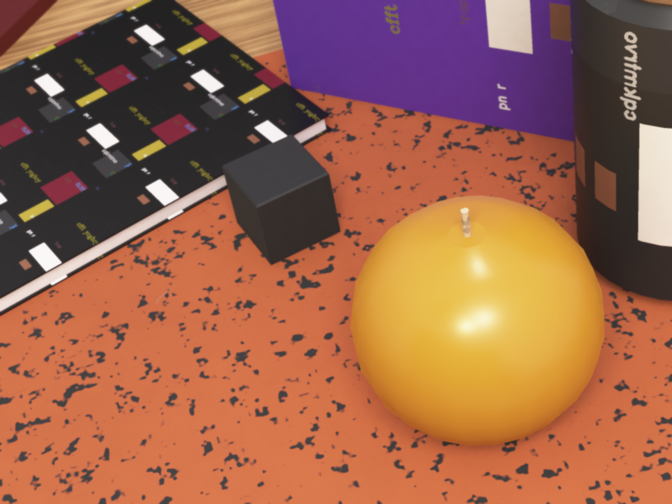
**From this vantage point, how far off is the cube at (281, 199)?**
Close to 506 mm.

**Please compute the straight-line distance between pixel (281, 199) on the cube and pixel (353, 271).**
Around 41 mm.

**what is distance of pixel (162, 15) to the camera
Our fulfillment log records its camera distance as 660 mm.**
660 mm.

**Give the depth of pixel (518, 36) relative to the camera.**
527 mm.

